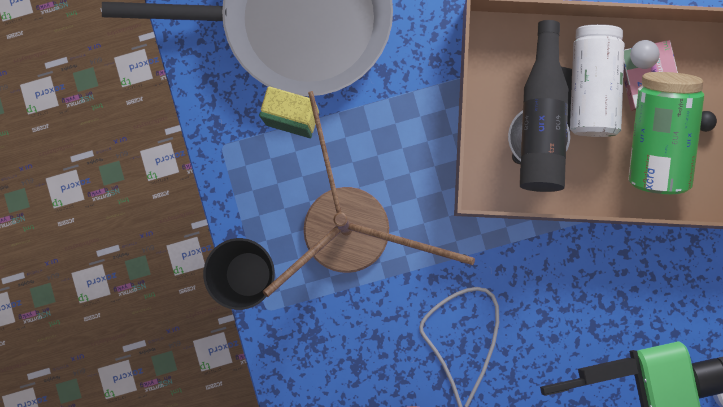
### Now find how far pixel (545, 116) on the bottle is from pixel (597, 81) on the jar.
Looks like 0.1 metres.

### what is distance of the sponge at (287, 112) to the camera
Depth: 1.43 metres.

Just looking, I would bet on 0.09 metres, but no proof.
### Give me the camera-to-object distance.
Around 1.43 metres.

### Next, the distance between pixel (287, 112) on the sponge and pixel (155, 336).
It's about 1.29 metres.

